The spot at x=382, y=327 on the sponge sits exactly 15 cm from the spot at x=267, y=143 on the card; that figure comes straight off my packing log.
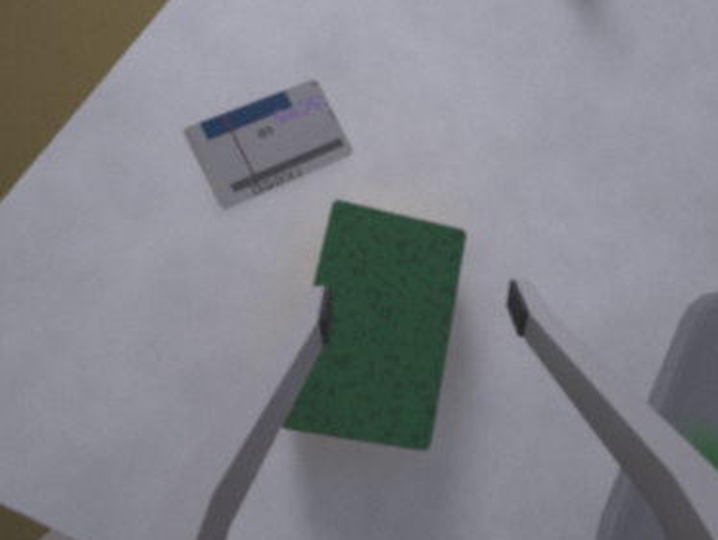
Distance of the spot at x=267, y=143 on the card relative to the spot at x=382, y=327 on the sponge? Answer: 15 cm.
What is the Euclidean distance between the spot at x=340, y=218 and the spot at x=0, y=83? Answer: ~136.9 cm.
